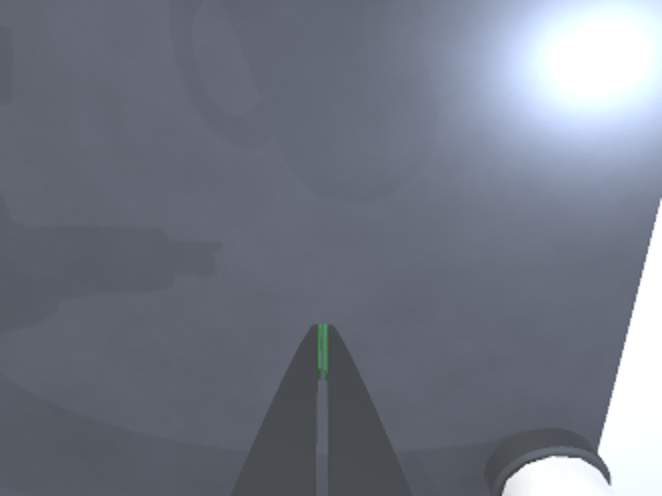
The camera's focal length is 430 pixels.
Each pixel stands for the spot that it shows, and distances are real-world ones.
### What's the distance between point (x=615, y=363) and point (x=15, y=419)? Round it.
About 46 cm, straight-line.

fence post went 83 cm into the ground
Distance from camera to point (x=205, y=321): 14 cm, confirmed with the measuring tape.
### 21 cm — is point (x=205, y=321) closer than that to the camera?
yes

